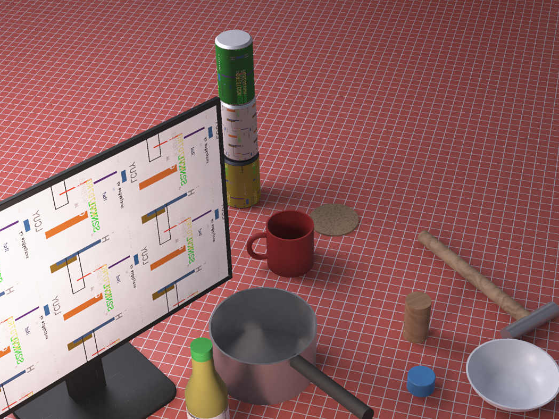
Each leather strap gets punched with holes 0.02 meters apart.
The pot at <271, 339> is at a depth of 1.7 meters.
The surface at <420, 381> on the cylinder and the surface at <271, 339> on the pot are 0.3 meters apart.
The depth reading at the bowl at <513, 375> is 1.6 meters.
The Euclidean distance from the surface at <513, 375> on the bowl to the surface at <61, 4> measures 1.6 meters.
